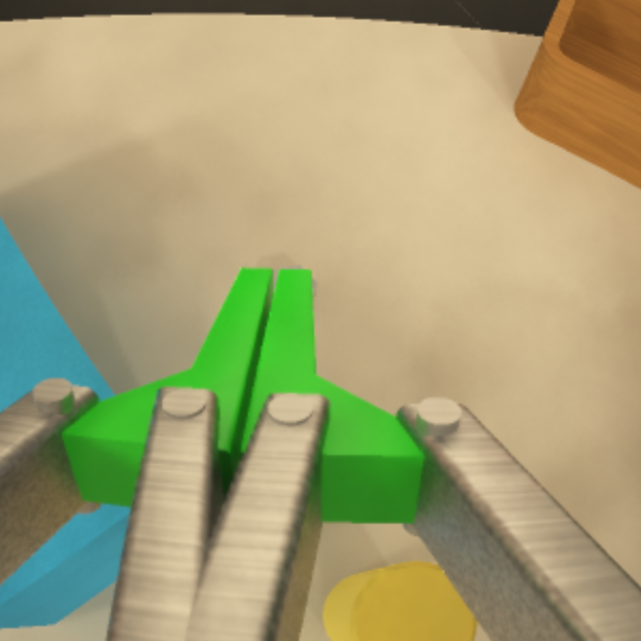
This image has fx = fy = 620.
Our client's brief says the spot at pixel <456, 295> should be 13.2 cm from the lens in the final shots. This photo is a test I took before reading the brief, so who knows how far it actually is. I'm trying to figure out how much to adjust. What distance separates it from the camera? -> ~18.3 cm
